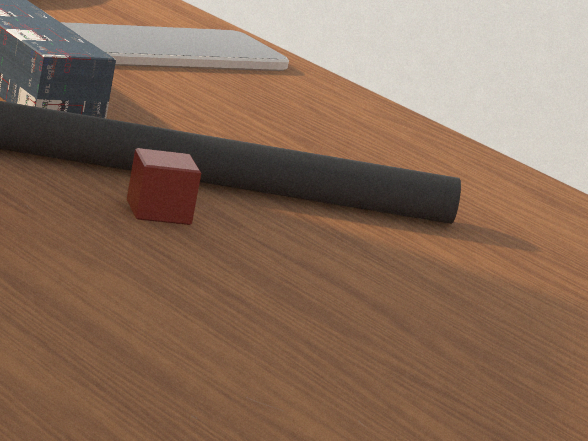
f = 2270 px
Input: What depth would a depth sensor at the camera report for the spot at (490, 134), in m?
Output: 4.678
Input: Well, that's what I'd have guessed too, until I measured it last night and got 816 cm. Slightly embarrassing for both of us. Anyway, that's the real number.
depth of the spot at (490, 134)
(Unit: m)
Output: 8.16
